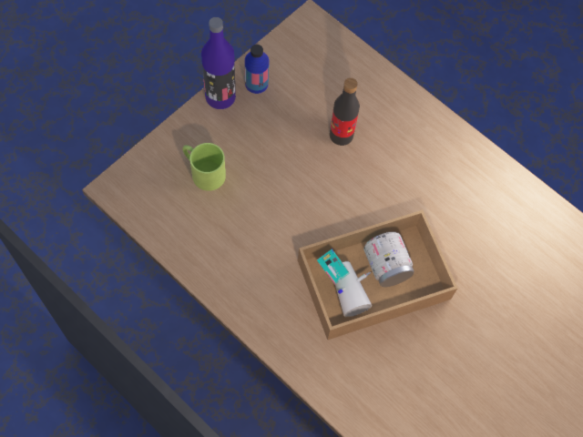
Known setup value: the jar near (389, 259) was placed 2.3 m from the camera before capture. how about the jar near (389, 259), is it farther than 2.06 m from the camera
yes
